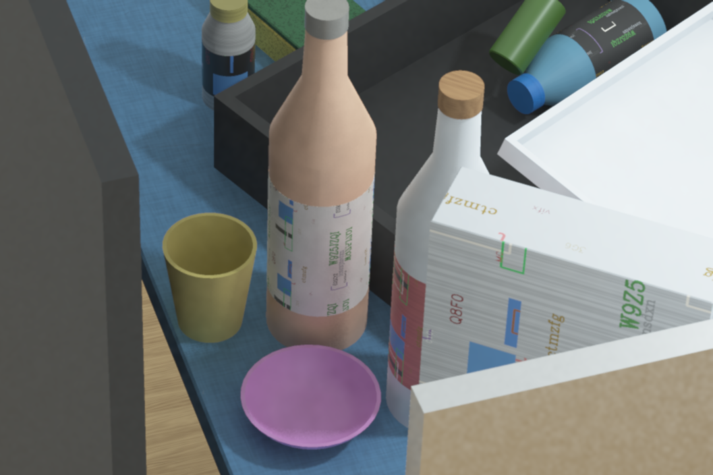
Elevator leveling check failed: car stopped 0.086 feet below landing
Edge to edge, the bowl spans 0.3 feet.
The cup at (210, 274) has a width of 0.2 feet.
